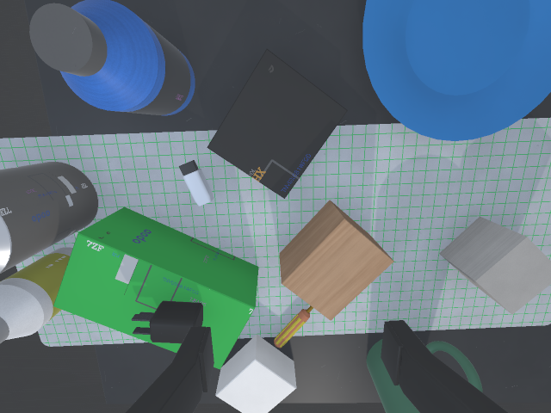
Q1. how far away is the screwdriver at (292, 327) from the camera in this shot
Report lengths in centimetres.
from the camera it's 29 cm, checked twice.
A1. 29 cm.

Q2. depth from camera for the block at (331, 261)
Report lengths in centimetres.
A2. About 21.9 cm.

